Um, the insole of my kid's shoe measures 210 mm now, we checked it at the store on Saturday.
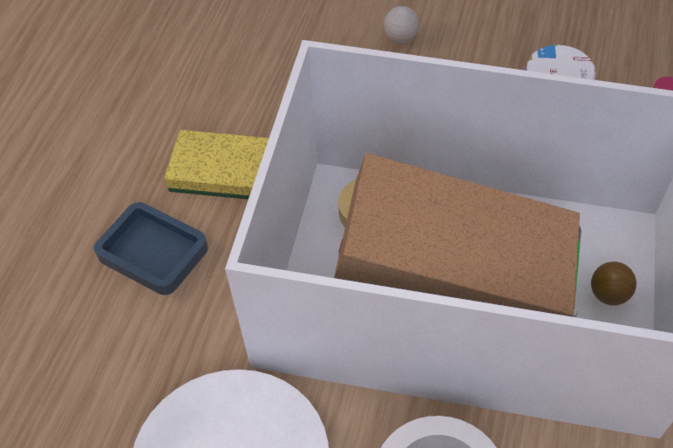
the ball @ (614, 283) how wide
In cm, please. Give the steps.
Distance ≈ 81.2 cm
Edge pixels: (591, 283), (635, 283)
Apparent size = 635 − 591 = 44 px
Focal length ≈ 850 px
Actual size = distance × apparent size / focal length = 81.2 × 44 / 850 = 4.2 cm
